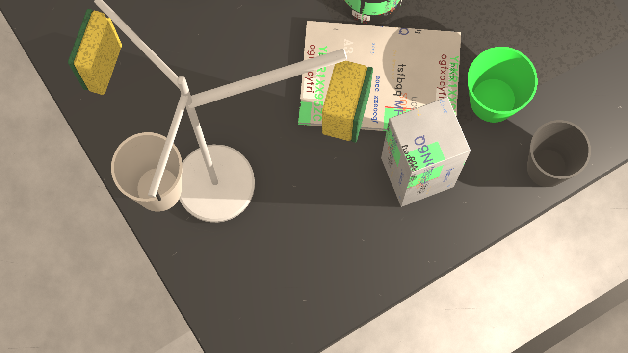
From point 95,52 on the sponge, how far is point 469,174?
Straight line: 0.6 m.
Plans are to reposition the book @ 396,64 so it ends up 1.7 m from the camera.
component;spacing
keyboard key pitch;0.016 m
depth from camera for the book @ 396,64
About 1.81 m from the camera.
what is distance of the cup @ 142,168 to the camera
Roughly 1.48 m from the viewpoint.
